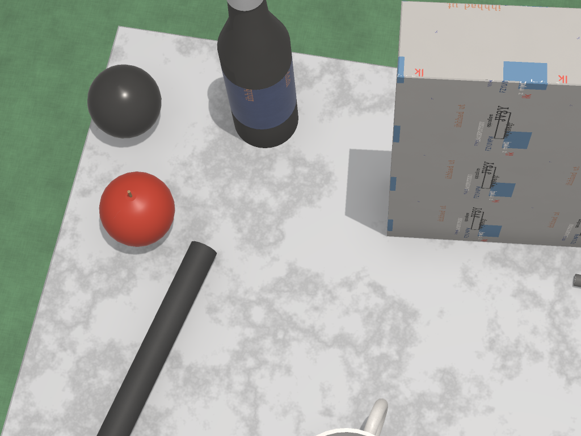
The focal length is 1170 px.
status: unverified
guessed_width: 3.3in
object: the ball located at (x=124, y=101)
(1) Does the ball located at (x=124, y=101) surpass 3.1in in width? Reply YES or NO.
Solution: NO
